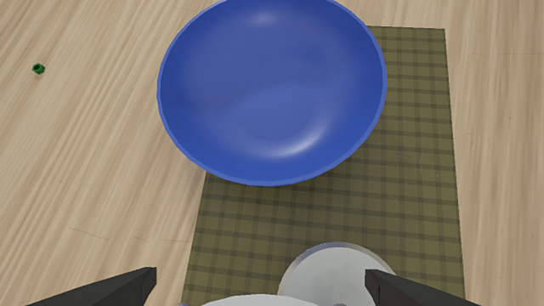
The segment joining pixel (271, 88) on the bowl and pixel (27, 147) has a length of 0.236 m.
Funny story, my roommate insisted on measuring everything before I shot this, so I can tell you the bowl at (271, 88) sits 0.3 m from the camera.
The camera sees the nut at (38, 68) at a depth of 0.335 m.
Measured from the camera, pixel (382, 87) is 0.24 m away.
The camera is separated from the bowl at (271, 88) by 0.3 m.
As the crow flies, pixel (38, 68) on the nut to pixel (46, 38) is 0.038 m.
